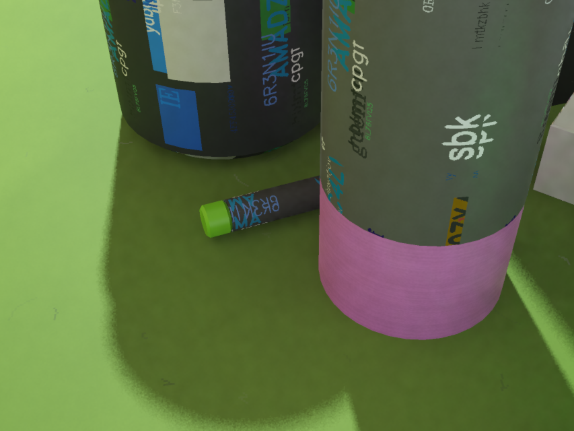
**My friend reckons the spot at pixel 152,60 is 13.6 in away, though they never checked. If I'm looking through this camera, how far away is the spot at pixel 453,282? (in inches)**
8.3 in

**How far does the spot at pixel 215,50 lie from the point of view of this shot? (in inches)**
9.9 in

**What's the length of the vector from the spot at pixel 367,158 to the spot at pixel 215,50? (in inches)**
3.4 in

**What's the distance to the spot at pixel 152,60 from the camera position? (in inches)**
10.3 in

